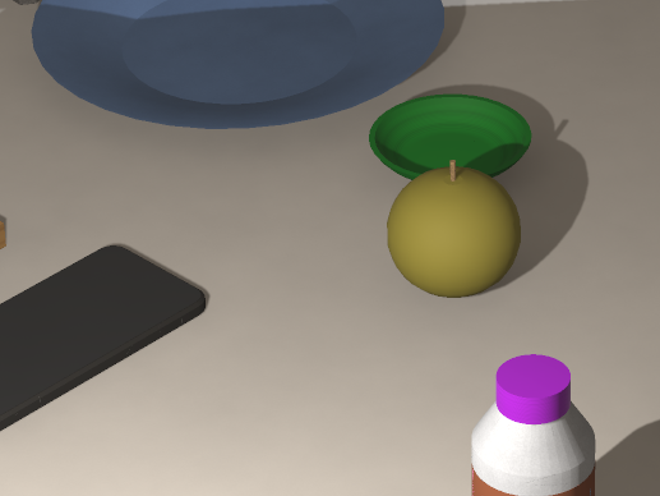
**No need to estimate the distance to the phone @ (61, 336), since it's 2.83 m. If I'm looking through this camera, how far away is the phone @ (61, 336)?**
2.83 m, going by the figure you gave.

